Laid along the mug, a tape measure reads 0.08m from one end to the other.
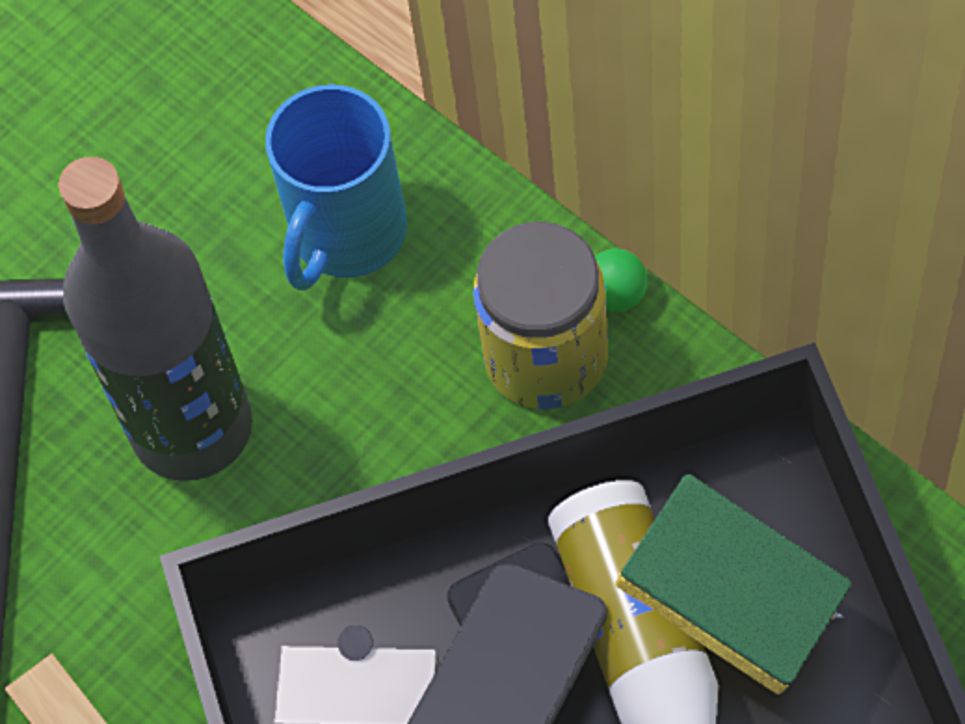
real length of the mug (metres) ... 0.08
